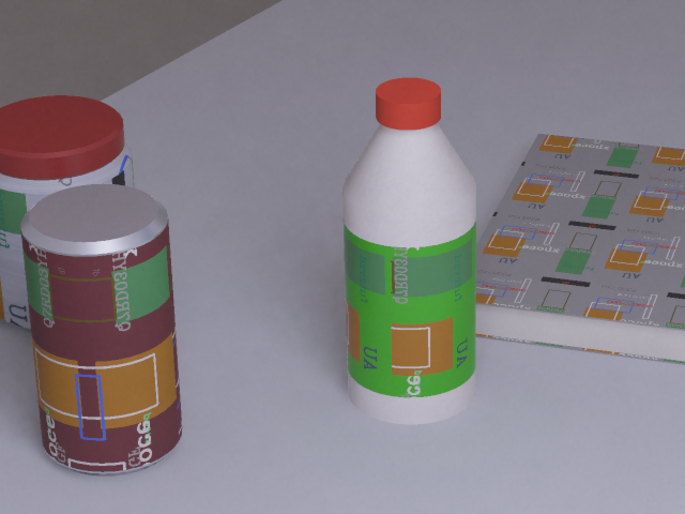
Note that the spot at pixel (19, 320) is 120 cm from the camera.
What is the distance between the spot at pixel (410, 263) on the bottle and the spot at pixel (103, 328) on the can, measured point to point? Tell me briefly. 15 cm
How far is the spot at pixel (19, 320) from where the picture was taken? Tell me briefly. 120 cm, going by the figure you gave.
